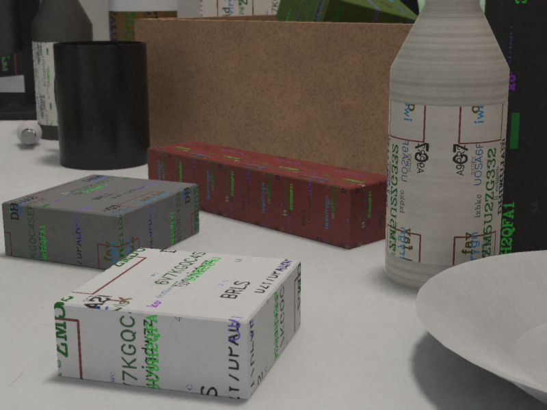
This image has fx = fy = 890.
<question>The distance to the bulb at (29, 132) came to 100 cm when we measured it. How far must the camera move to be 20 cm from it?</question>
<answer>Going by the figure you gave, it's 80 cm.</answer>
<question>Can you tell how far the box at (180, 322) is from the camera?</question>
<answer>38 cm.</answer>
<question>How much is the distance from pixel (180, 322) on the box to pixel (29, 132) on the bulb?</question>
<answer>67 cm</answer>
